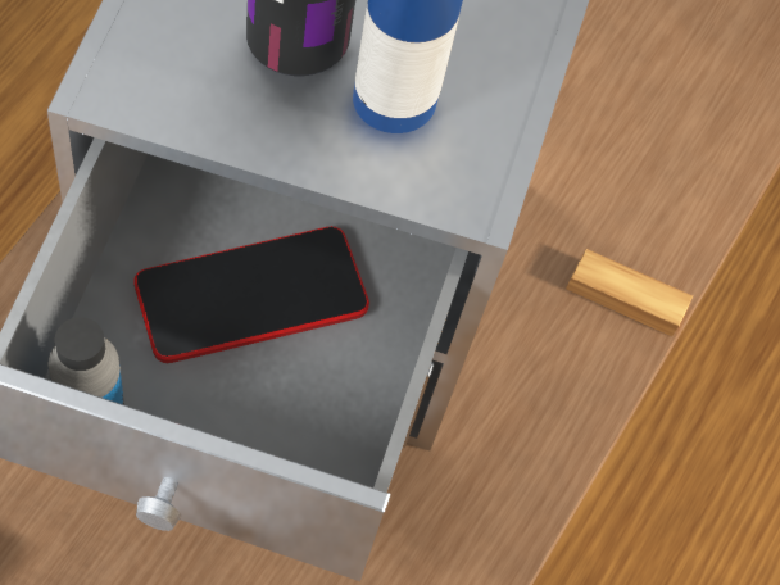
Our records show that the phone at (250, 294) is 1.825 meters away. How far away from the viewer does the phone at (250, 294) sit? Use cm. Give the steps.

Depth = 182.5 cm (given)
Answer: 182.5 cm
